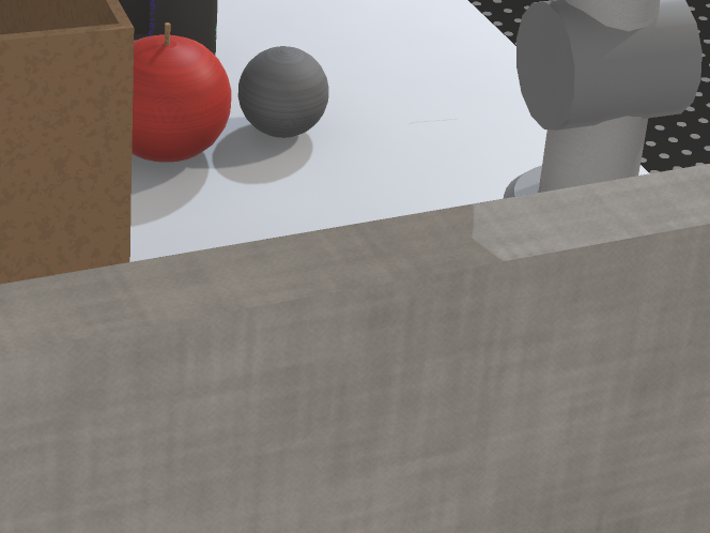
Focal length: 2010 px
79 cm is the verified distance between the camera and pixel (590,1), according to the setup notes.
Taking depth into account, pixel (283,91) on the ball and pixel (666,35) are 19.9 cm apart.
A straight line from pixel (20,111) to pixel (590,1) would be 24.6 cm long.
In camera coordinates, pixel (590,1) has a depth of 79 cm.
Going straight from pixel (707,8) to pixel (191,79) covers 244.4 cm.
